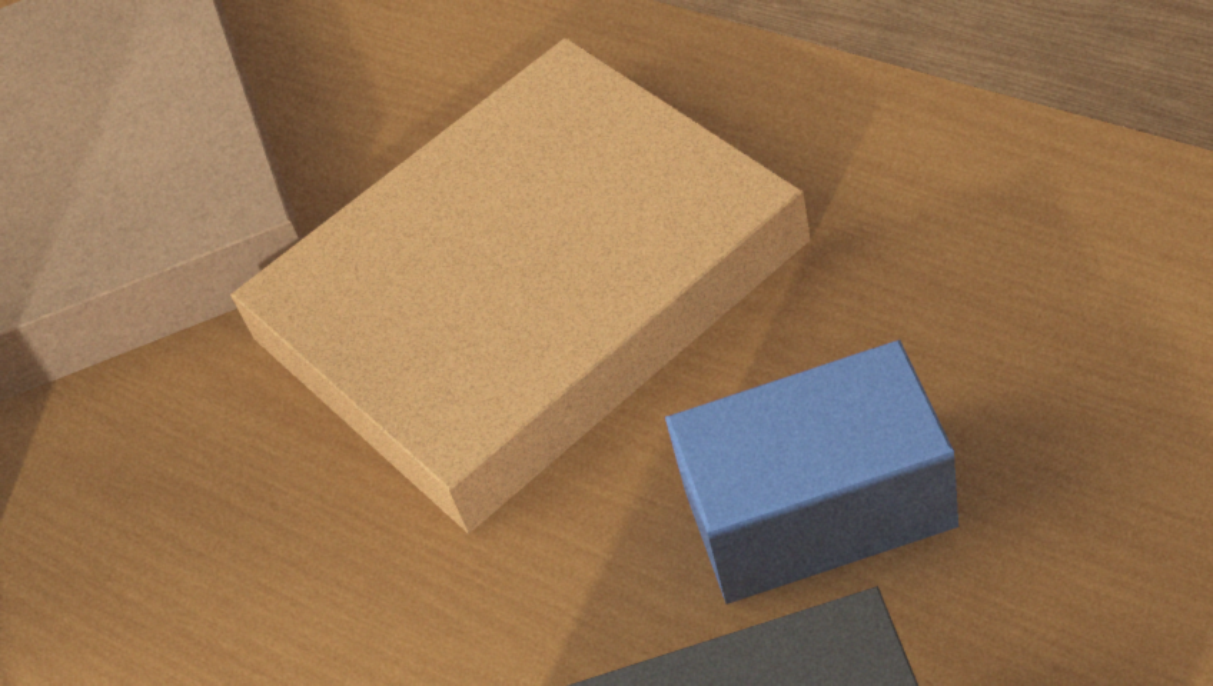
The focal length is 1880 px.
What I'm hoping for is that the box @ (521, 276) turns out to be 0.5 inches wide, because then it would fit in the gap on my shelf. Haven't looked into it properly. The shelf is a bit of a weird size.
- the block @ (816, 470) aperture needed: 3.3 inches
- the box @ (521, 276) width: 6.9 inches
